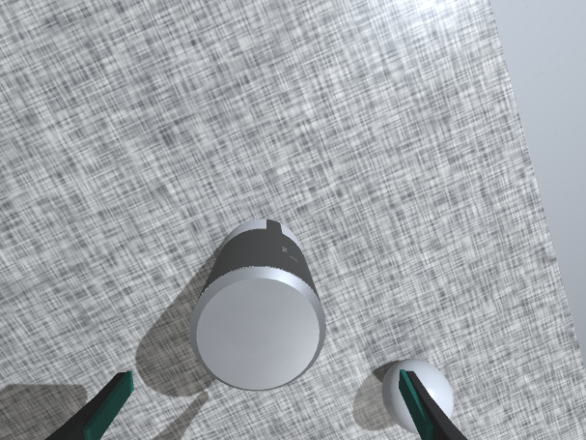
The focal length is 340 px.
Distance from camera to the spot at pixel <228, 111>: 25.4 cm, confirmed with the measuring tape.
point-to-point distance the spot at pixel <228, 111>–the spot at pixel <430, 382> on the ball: 26.1 cm
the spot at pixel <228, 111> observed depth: 25.4 cm
